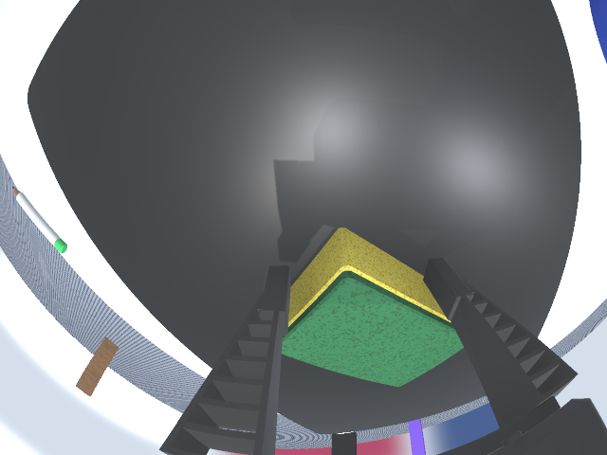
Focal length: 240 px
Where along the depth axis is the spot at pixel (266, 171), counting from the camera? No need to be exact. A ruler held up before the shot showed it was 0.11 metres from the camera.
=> 0.11 metres
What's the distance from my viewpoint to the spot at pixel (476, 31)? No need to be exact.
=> 0.07 metres
